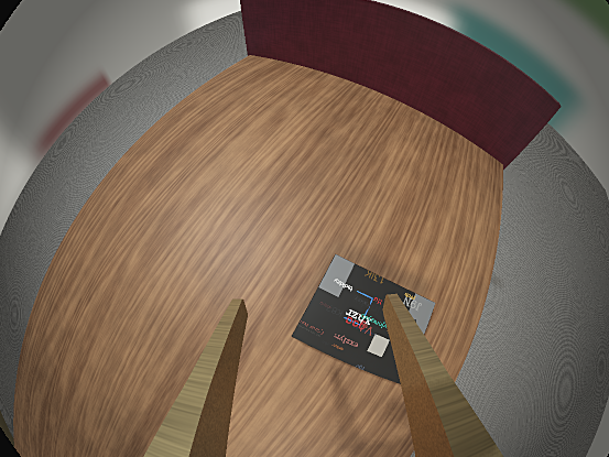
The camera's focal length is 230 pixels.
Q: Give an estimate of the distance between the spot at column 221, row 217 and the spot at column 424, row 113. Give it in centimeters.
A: 54.7 cm.
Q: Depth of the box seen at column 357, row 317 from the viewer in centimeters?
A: 27.8 cm.
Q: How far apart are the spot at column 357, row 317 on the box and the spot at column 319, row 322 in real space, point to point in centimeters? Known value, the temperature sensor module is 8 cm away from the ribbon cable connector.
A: 4.9 cm.
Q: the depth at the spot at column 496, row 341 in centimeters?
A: 100.1 cm.
